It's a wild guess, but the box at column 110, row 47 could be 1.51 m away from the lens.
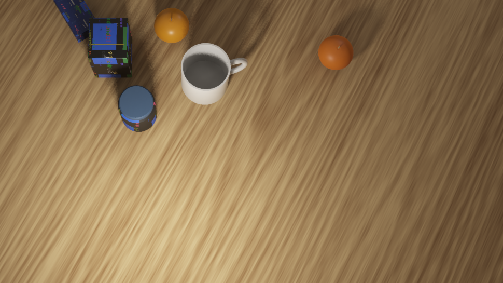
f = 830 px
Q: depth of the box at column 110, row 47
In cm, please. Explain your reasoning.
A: True span ~ 7.7 cm
Endpoints: (88, 47), (131, 47)
Span in pixels = 131 - 88 = 43 px
Depth = focal length * true span / span in pixels = 830 * 7.7 / 43 = 148.6 cm
